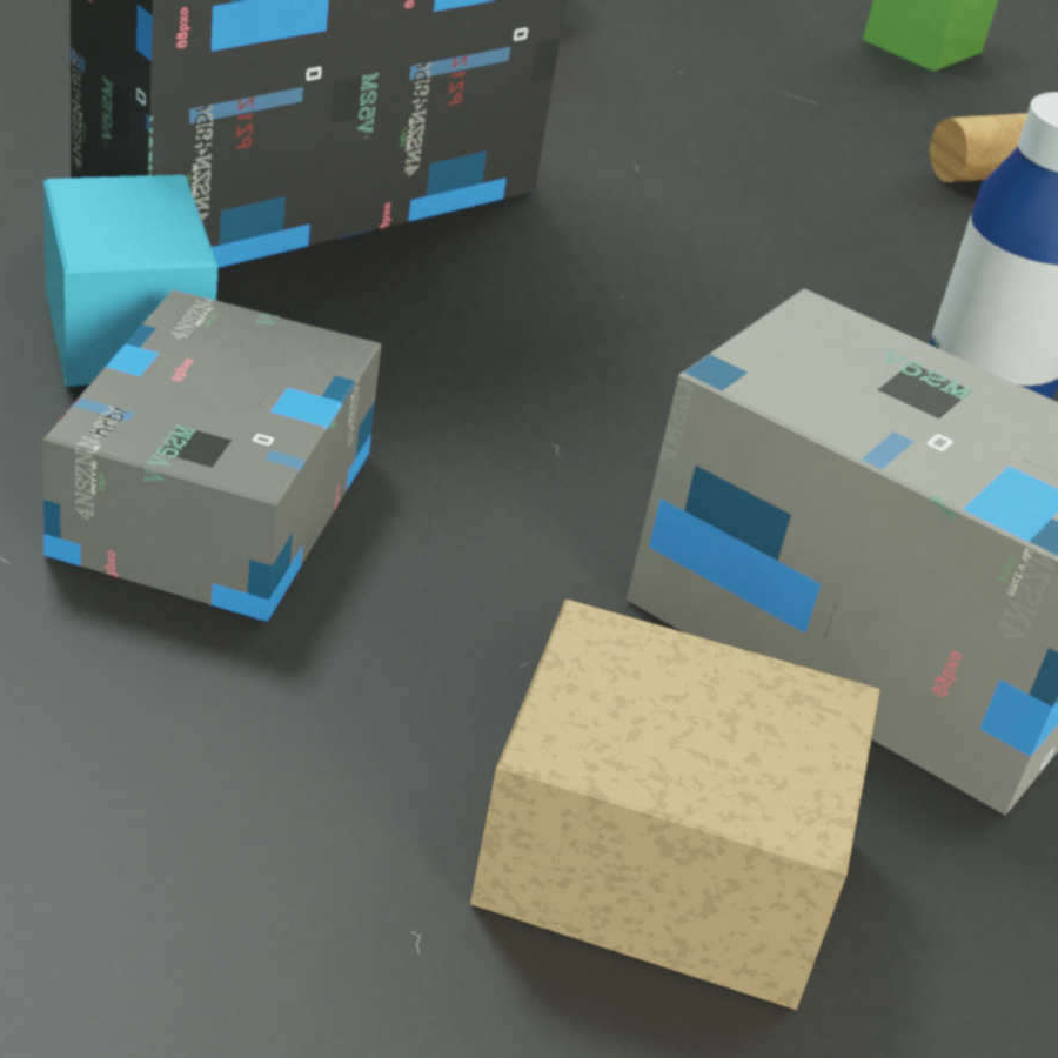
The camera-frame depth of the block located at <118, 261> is 56 cm.
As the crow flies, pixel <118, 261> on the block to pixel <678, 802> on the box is 25 cm.
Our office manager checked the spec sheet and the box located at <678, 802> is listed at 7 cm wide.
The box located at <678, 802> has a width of 7 cm.
